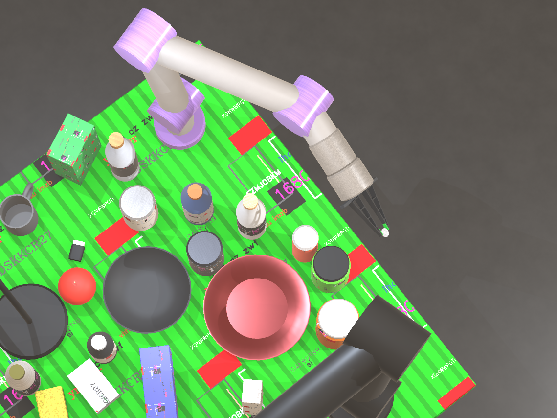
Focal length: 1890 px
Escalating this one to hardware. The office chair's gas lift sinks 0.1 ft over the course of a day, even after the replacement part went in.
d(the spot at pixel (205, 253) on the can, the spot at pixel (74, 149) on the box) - 1.1 ft
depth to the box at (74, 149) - 12.5 ft
